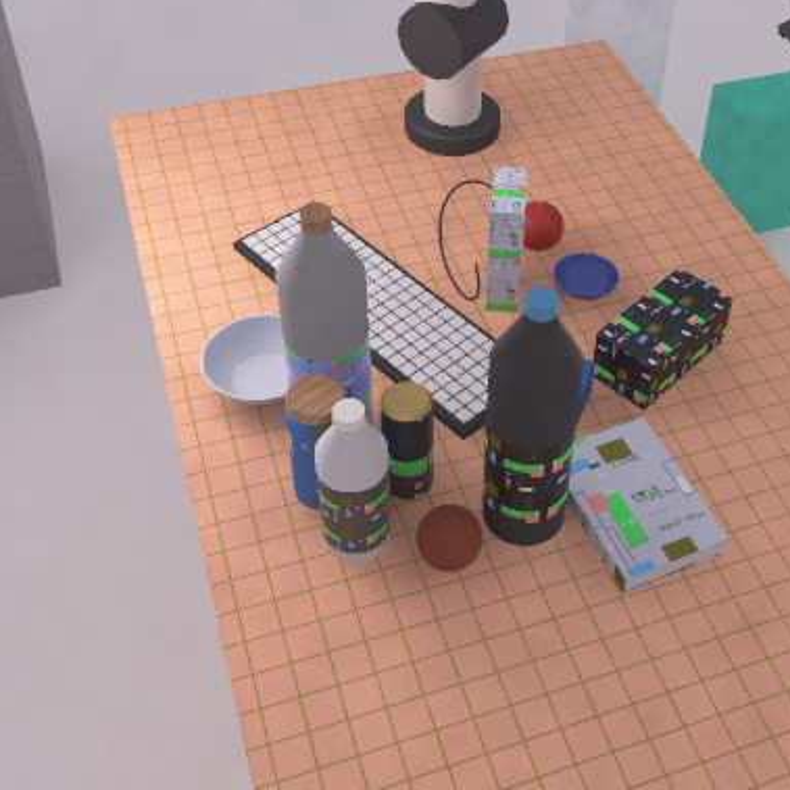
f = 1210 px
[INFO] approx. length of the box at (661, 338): 17.7 cm.
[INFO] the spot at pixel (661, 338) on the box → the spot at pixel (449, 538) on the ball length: 35.6 cm.
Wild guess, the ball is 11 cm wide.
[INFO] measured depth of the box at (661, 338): 137.2 cm.
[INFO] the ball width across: 6.3 cm.
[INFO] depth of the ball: 117.1 cm.
